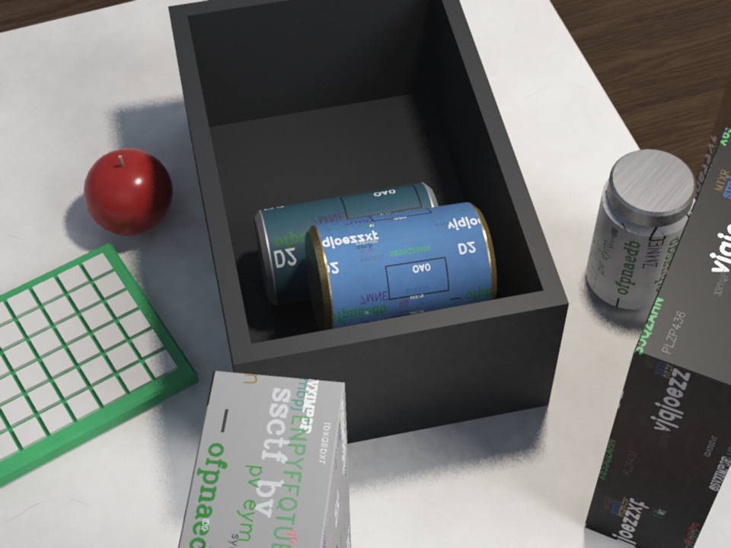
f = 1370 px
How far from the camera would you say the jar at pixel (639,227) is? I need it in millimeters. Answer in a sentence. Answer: The camera is 875 millimeters from the jar at pixel (639,227).
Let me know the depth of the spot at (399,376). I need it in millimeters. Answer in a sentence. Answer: Its depth is about 836 millimeters.
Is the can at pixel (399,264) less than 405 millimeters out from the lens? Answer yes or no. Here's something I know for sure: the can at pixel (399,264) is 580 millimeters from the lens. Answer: No
